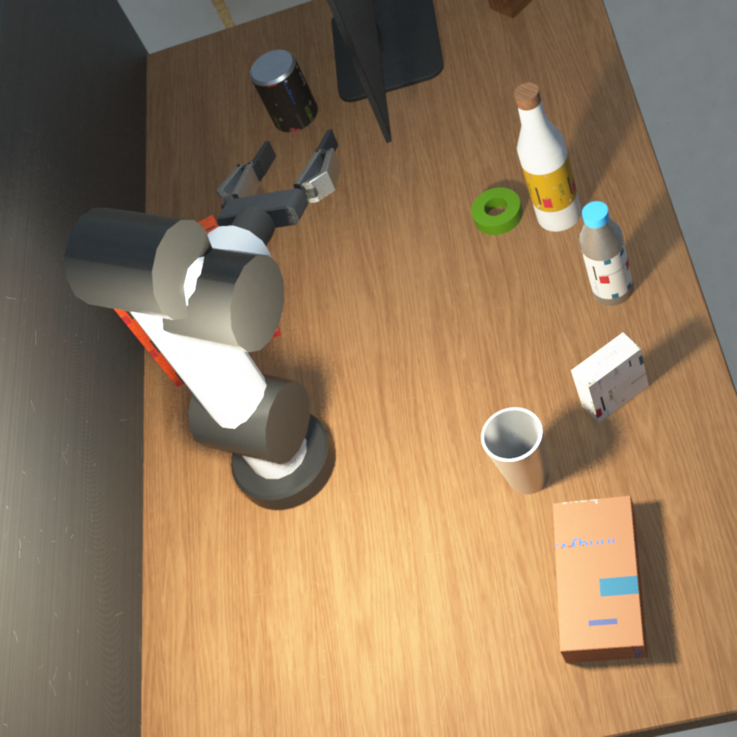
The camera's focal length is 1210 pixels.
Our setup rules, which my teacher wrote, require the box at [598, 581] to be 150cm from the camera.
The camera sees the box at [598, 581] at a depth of 129.4cm.
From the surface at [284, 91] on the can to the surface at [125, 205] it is 29.2cm.
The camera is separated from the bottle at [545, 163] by 150.8cm.
